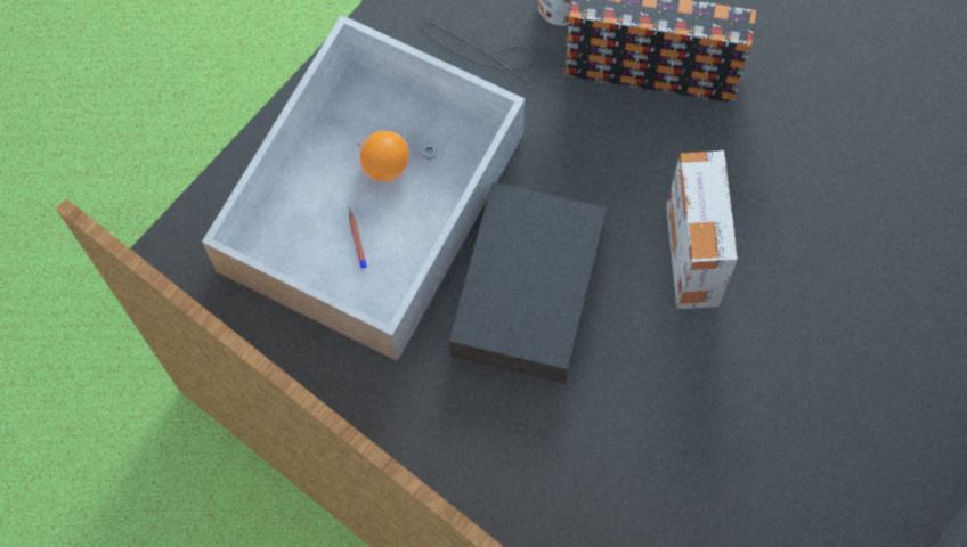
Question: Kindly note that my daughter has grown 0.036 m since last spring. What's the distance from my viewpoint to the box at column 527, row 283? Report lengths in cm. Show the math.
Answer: Actual size ≈ 17.0 cm
Edges: (469, 267), (586, 296)
Size in the image = √((586 − 469)² + (296 − 267)²) = 121 px
Focal length ≈ 1610 px
Distance = focal length × actual size ÷ size in the image = 1610 × 17.0 ÷ 121 = 226.2 cm
